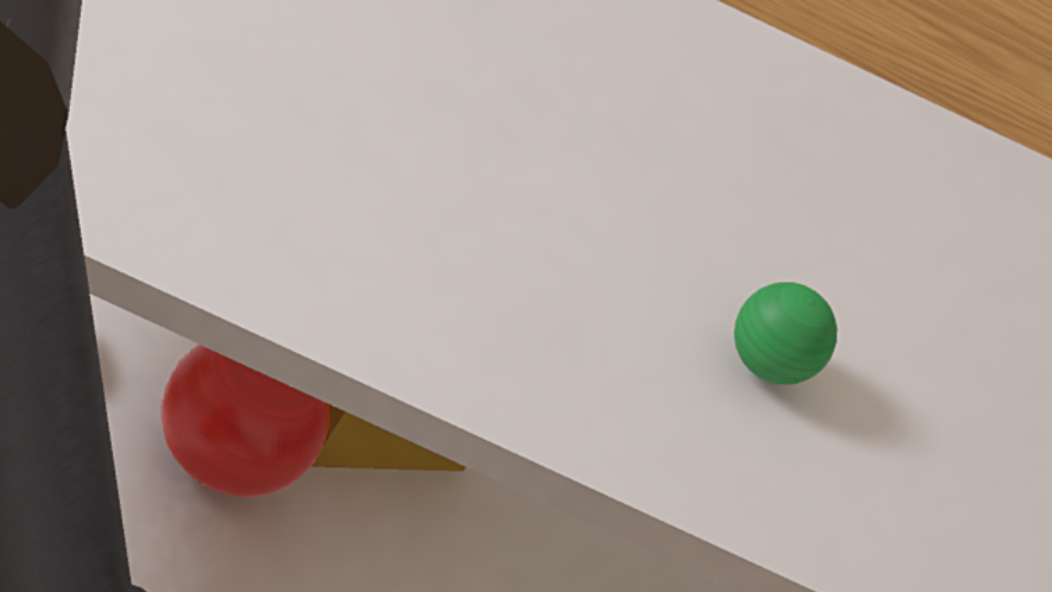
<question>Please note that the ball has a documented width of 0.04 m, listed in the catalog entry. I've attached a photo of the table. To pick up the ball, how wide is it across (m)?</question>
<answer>0.04</answer>
